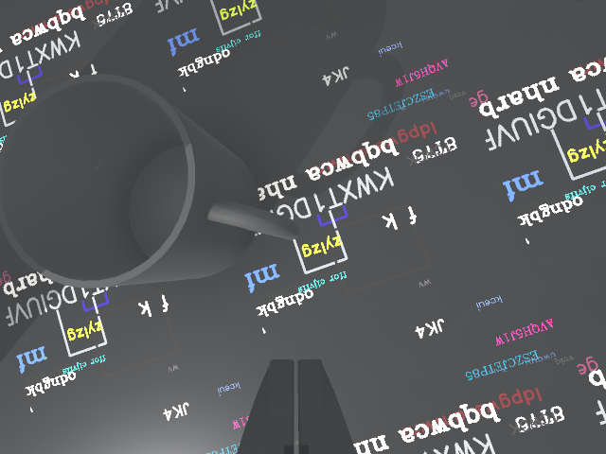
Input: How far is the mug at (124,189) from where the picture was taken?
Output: Approximately 300 millimetres
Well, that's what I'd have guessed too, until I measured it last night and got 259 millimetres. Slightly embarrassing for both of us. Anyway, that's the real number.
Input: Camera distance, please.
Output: 259 millimetres
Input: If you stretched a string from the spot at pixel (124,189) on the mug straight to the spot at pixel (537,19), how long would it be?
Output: Approximately 236 millimetres
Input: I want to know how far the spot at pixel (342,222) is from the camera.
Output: Approximately 252 millimetres
